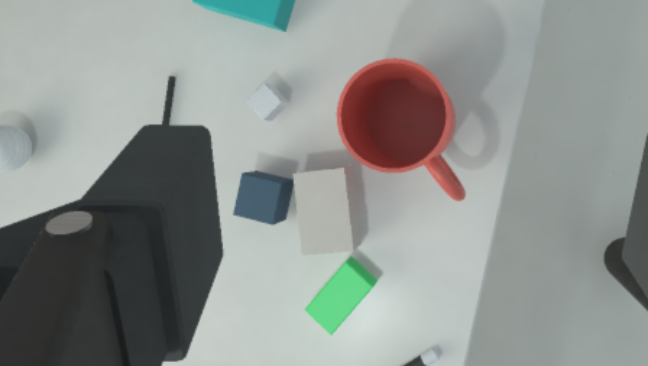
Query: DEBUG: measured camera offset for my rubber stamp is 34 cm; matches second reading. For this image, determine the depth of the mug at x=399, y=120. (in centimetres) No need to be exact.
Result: approximately 49 cm
